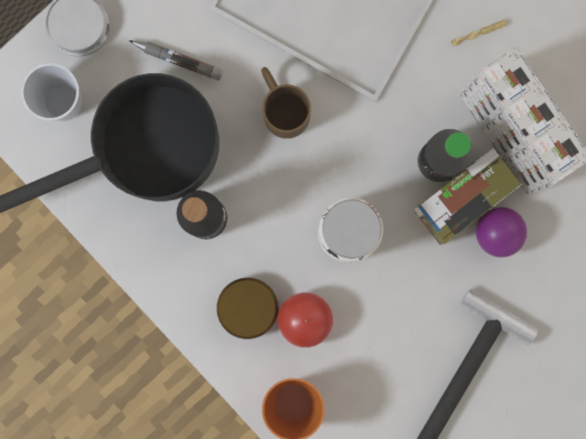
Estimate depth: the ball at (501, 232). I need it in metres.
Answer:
1.86 meters
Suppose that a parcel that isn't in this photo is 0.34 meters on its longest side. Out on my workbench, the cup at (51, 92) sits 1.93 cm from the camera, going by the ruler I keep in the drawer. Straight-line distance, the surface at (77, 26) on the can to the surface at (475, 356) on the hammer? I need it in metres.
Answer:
0.72 meters
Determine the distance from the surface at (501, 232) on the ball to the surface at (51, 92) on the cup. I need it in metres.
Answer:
0.65 meters
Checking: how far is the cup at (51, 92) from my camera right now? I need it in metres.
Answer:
I think there's been a mix-up: it looks like 1.93 meters, not 1.93 cm.
